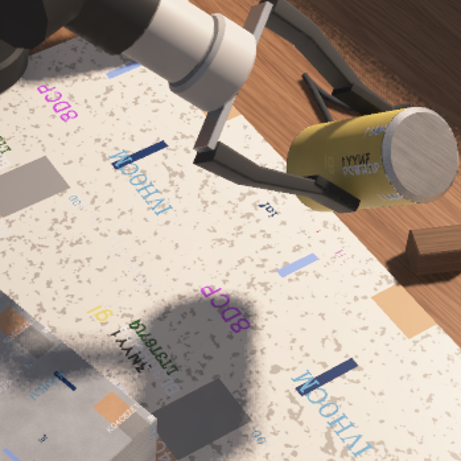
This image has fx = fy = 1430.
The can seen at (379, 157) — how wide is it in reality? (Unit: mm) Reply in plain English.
Around 63 millimetres, I'd say.

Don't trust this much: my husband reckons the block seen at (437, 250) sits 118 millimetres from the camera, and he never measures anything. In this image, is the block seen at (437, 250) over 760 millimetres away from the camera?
Yes.

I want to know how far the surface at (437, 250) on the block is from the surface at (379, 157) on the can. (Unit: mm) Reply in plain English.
It's about 204 millimetres.

